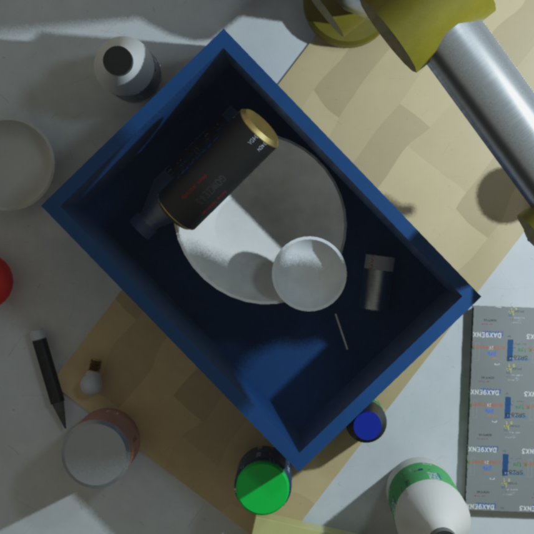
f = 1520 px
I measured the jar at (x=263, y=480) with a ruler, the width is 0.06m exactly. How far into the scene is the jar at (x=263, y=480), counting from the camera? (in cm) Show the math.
Physical size ≈ 6.0 cm (given)
Endpoints: (234, 480), (291, 480)
Size in pixels = 291 - 234 = 57 px
Depth = focal length × physical size / size in pixels = 1520 × 6.0 / 57 = 160.0 cm
